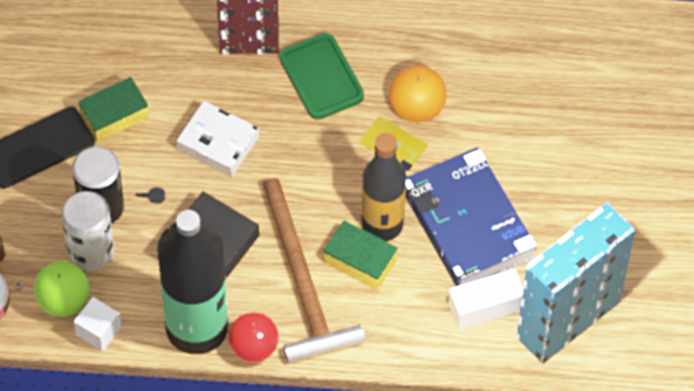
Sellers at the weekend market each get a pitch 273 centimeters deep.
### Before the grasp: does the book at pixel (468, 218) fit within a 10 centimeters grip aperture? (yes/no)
no

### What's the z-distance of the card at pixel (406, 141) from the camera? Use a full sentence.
Measured from the camera, the card at pixel (406, 141) is 405 centimeters away.

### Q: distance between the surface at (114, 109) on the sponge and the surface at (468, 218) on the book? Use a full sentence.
As the crow flies, the surface at (114, 109) on the sponge to the surface at (468, 218) on the book is 53 centimeters.

